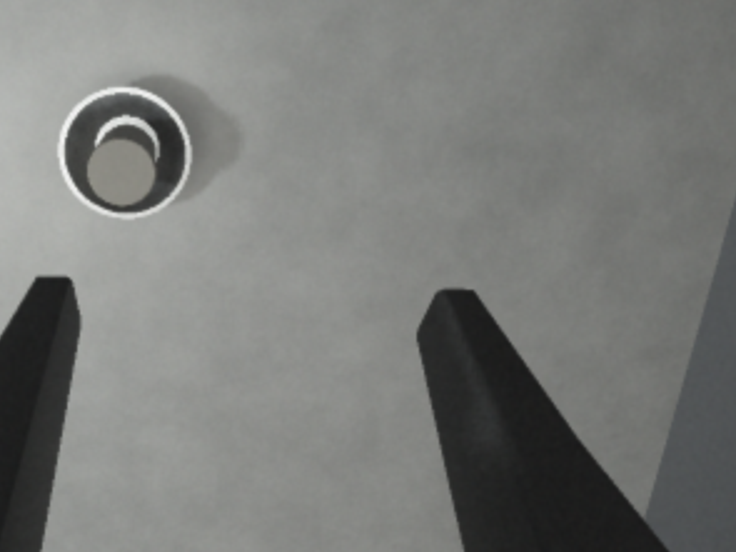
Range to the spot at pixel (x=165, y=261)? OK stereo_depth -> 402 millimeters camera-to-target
402 millimeters.
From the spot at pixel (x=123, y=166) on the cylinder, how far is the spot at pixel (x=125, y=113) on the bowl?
65 millimeters.
